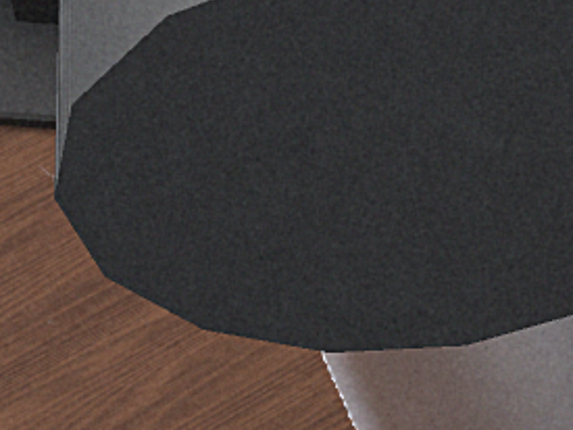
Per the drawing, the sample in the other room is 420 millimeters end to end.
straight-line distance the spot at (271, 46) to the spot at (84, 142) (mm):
32
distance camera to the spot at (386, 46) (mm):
248
